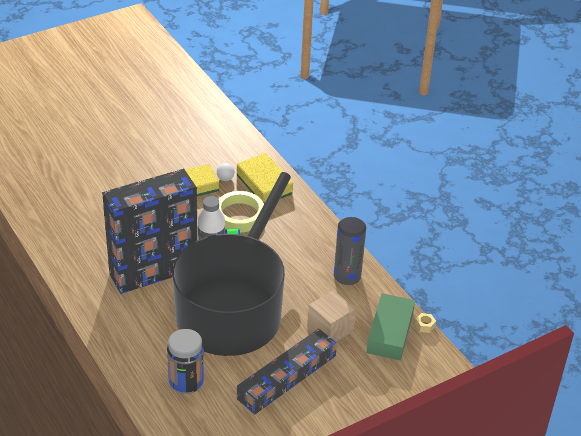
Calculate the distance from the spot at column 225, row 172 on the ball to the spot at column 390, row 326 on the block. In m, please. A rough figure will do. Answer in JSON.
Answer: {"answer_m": 0.5}
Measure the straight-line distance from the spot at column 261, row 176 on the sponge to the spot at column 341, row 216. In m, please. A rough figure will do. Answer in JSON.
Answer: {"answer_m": 0.9}
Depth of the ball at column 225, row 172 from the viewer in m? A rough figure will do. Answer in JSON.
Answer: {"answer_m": 2.5}
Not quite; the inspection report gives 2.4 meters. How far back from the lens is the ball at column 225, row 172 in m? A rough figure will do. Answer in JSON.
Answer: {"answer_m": 2.4}
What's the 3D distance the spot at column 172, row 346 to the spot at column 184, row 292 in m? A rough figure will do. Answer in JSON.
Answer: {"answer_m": 0.2}
